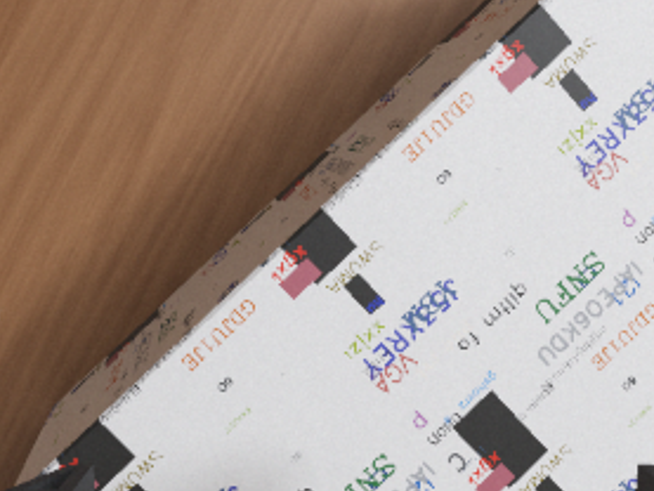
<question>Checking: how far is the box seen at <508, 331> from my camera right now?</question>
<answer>I'd say 176 mm.</answer>
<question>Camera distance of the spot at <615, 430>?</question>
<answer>184 mm from the camera.</answer>
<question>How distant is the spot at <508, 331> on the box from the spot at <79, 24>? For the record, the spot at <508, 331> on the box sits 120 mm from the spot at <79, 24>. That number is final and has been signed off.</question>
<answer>It comes to 120 mm.</answer>
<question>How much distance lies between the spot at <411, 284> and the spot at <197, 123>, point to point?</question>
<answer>74 mm</answer>
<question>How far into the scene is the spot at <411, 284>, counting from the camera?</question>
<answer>The depth is 158 mm.</answer>
